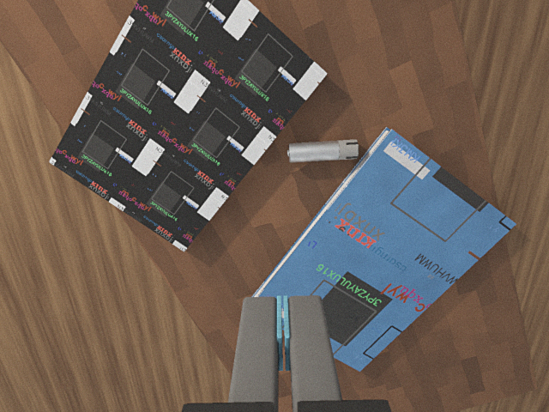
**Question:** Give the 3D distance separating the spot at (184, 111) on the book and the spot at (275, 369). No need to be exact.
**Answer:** 0.18 m.

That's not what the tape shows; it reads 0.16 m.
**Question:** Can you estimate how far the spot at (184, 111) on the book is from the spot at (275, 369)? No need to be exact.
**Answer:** 0.16 m.

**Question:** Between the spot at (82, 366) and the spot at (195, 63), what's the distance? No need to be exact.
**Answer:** 0.29 m.

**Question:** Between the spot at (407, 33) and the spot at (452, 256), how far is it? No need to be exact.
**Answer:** 0.16 m.

